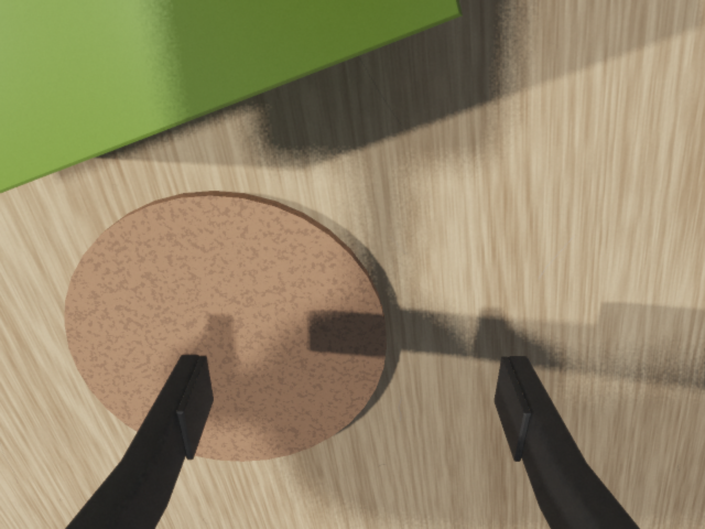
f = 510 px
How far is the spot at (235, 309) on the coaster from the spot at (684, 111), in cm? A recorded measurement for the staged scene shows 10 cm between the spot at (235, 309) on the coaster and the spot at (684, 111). 10 cm
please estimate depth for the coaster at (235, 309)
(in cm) ~11.4 cm
